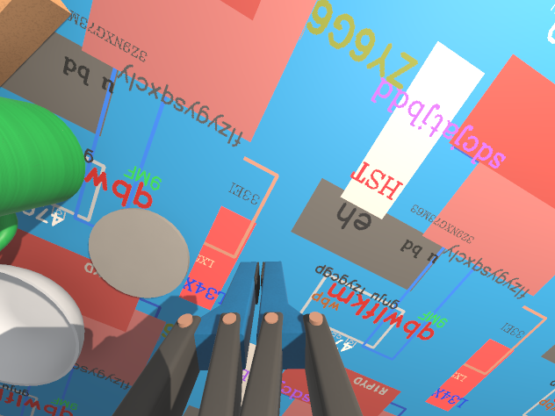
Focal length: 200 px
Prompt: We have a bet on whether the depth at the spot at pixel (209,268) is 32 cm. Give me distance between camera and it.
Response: Roughly 20.6 cm from the viewpoint.

